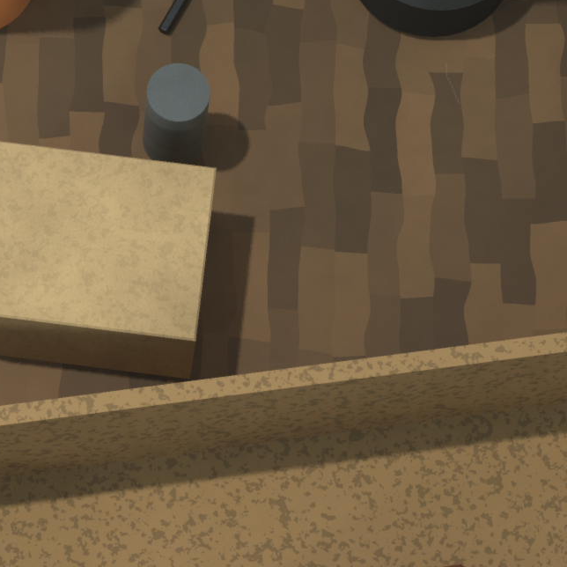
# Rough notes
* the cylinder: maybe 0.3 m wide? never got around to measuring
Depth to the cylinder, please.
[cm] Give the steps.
True span ≈ 2.5 cm
Opposite edges: (145, 109), (206, 116)
Span in the image = √((206 − 145)² + (116 − 109)²) = 61 px
Focal length ≈ 3100 px
Distance from the camera = focal length × true span ÷ span in the image = 3100 × 2.5 ÷ 61 = 127.0 cm
